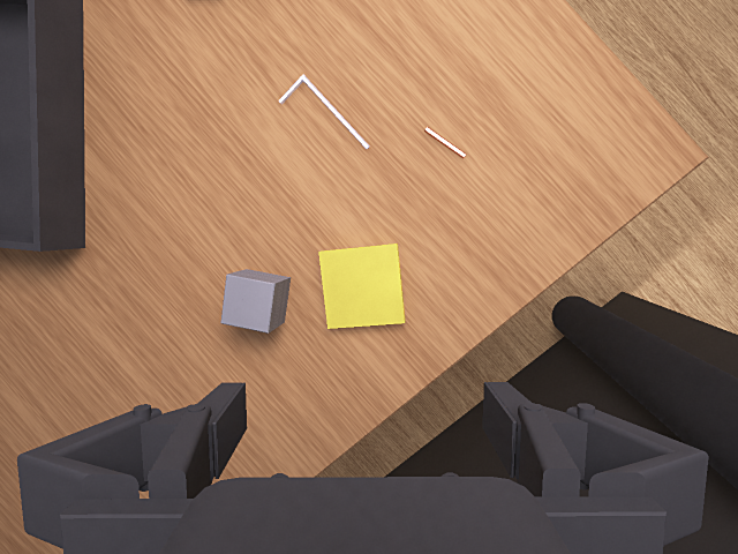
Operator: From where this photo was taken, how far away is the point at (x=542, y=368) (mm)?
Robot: 952 millimetres.
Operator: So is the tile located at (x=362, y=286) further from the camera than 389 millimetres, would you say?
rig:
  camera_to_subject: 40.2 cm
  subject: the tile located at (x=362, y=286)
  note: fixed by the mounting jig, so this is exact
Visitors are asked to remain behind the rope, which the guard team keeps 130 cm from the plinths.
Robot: Yes.
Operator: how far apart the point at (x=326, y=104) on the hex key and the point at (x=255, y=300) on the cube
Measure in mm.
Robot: 182 millimetres.
